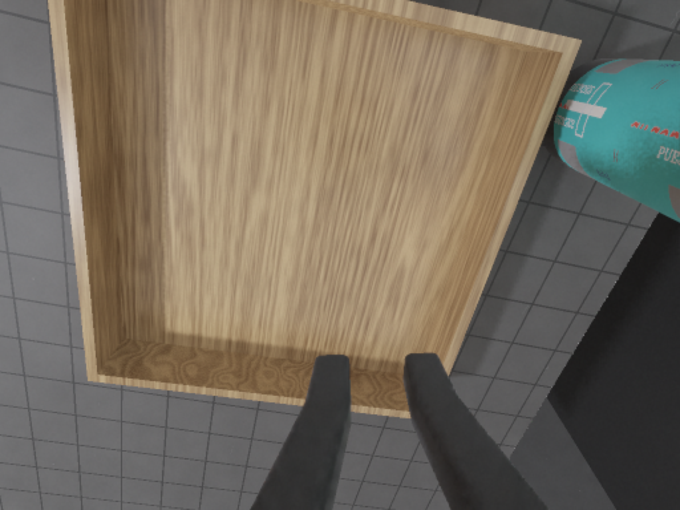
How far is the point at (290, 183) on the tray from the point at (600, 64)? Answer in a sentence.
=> They're about 170 millimetres apart.
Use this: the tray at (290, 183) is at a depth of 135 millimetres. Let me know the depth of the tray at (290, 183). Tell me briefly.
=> 135 millimetres from the camera.
